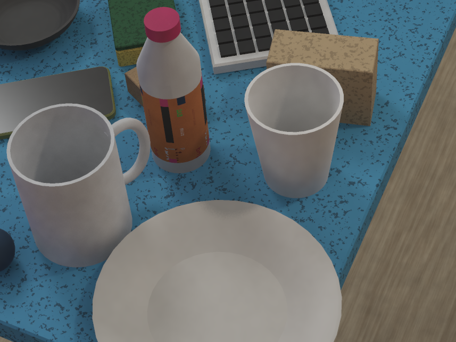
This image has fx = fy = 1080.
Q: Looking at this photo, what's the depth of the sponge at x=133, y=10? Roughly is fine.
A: about 1.12 metres
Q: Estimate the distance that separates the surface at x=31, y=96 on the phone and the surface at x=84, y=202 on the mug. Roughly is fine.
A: about 0.23 metres
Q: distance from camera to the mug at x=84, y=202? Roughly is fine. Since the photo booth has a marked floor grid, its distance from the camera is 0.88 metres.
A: 0.88 metres
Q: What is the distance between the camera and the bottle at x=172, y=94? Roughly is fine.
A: about 0.92 metres
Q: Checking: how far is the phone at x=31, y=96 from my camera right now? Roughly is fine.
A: about 1.08 metres
